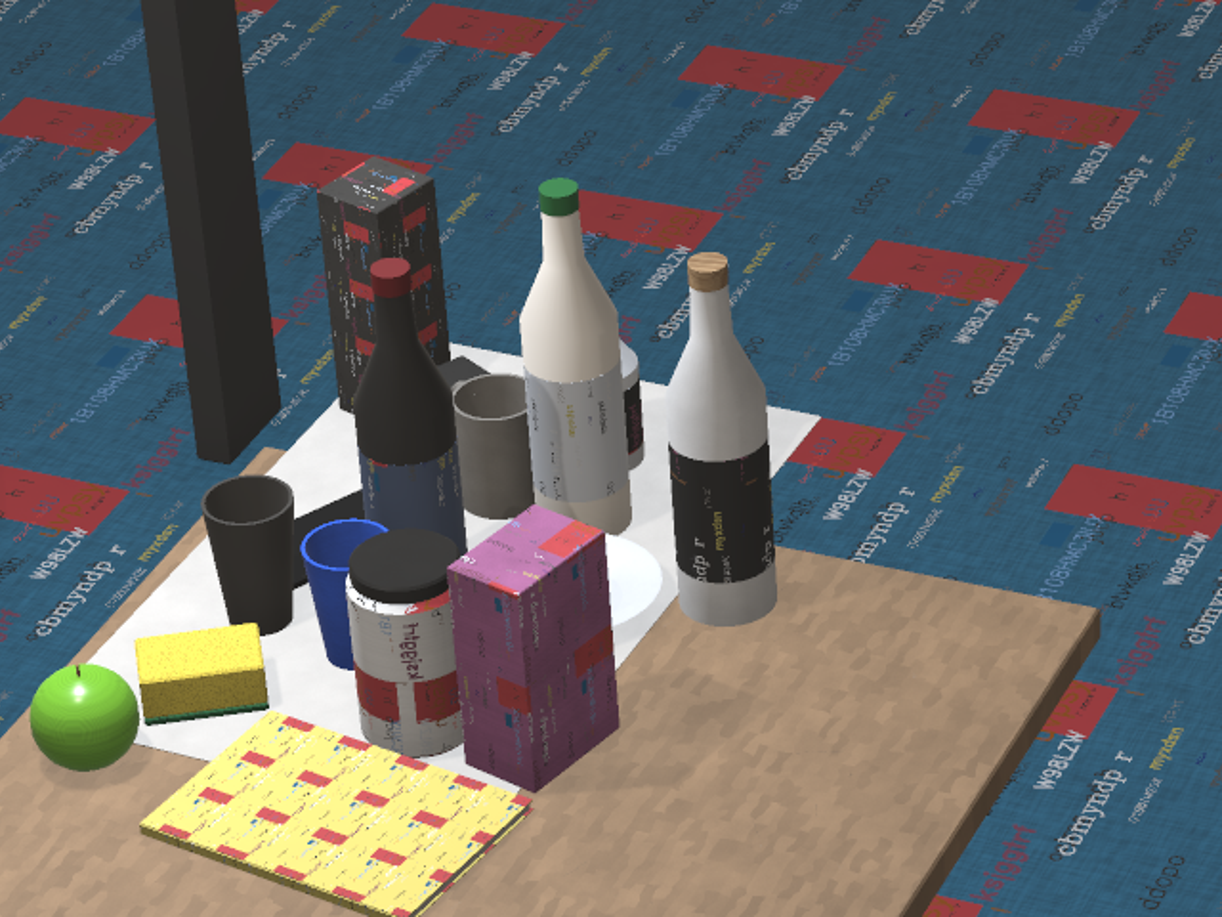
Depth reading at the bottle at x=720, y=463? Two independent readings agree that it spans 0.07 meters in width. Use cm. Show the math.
Actual size = 7.0 cm (your figure)
Opposite edges: (670, 442), (769, 436)
Size in pixels = √((769 − 670)² + (442 − 436)²) = 99 px
Focal length ≈ 5250 px
Distance = focal length × actual size ÷ size in pixels = 5250 × 7.0 ÷ 99 = 371.2 cm
